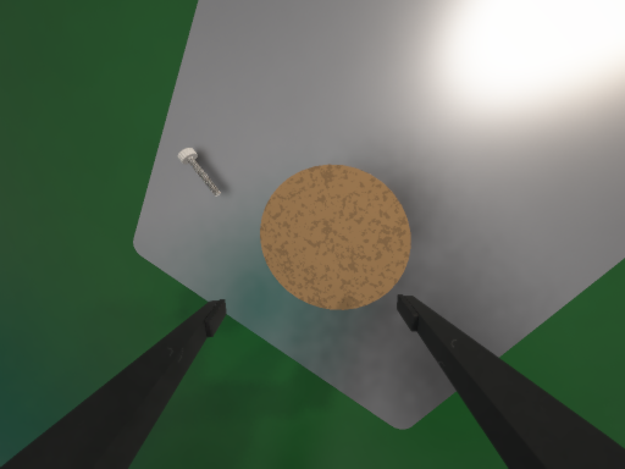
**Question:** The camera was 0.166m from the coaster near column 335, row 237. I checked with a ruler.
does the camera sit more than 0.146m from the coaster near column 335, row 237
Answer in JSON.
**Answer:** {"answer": true}

